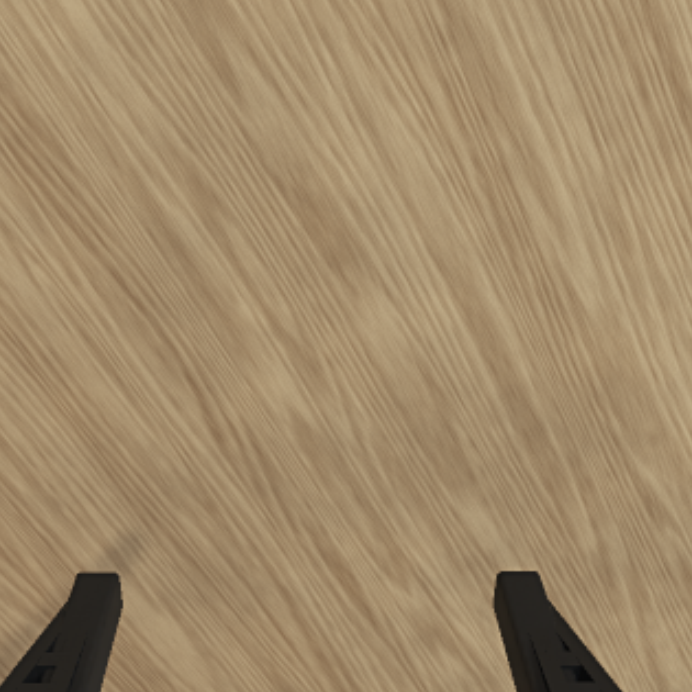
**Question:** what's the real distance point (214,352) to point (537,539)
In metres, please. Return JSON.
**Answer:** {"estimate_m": 0.145}

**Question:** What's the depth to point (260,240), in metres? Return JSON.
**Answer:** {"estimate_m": 0.296}

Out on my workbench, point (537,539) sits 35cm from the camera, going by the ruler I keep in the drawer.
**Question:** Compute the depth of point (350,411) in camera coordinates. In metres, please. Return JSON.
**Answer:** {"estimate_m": 0.323}

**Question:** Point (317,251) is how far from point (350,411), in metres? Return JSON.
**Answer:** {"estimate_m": 0.06}

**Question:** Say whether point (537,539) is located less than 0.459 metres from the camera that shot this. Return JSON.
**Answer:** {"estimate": true}

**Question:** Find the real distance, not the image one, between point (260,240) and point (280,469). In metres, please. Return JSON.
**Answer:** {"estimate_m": 0.087}

